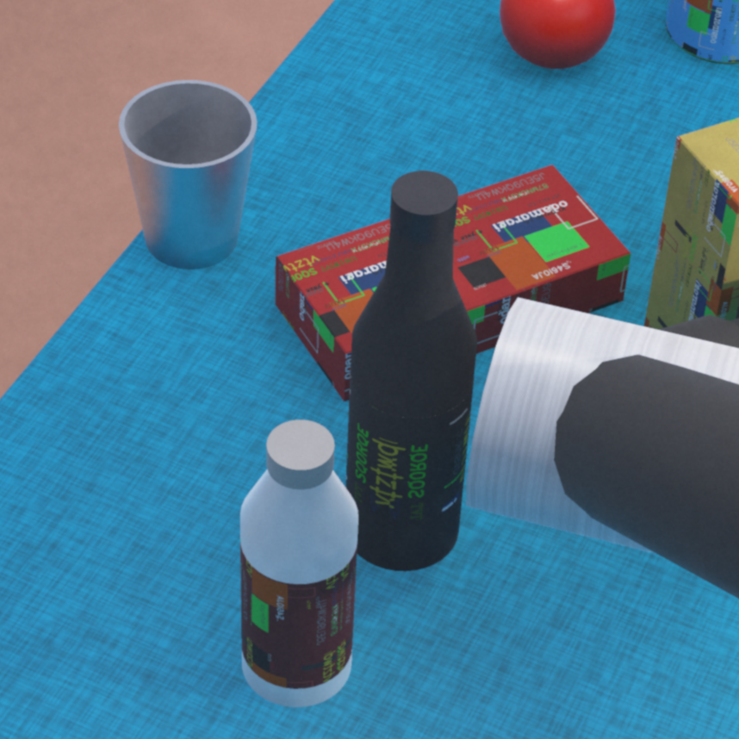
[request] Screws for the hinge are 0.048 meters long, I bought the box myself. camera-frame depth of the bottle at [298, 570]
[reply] 1 meter
